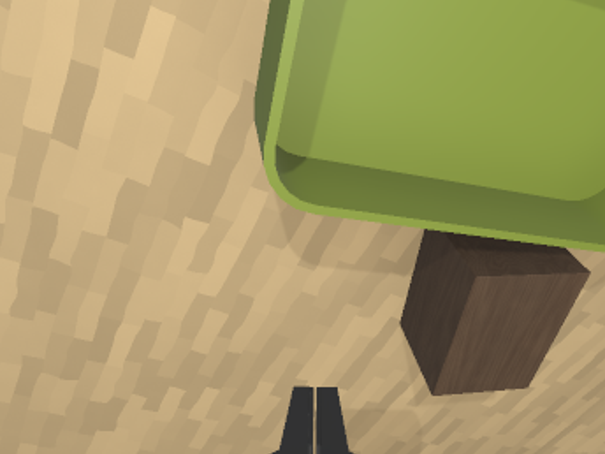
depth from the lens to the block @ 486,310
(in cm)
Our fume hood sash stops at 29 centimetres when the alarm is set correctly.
23 cm
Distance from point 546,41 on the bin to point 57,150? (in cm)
22.8 cm
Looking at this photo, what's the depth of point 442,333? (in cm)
25 cm
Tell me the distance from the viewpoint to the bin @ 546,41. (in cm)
22.9 cm
